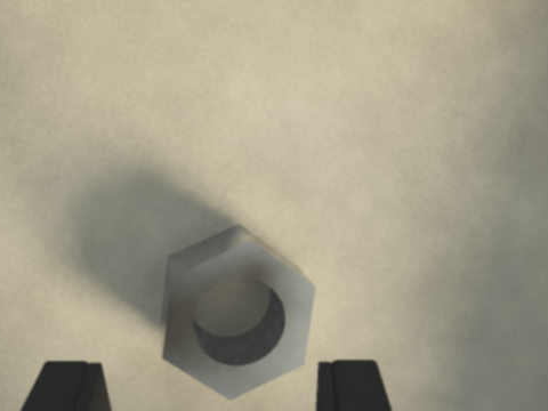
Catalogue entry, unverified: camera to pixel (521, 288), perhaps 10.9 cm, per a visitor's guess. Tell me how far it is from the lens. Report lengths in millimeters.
174 mm.
